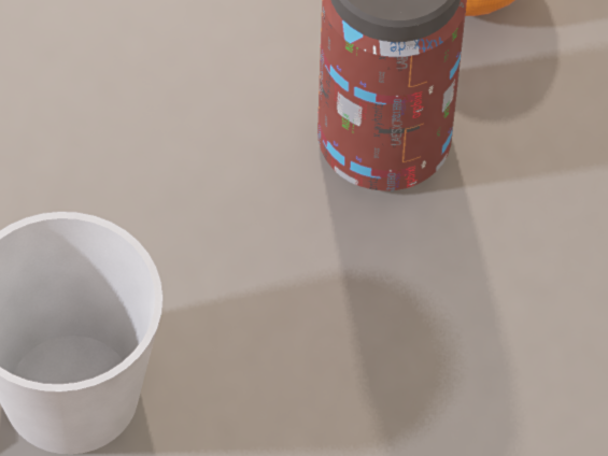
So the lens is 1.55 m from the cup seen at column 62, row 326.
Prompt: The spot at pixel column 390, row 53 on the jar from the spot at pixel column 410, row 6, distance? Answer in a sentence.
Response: A straight line from the spot at pixel column 390, row 53 on the jar to the spot at pixel column 410, row 6 would be 0.03 m long.

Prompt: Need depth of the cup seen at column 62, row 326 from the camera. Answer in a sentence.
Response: Along the camera's viewing axis, the cup seen at column 62, row 326 is 1.55 m out.

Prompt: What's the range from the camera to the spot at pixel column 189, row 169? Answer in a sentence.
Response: Measured from the camera, the spot at pixel column 189, row 169 is 1.61 m away.

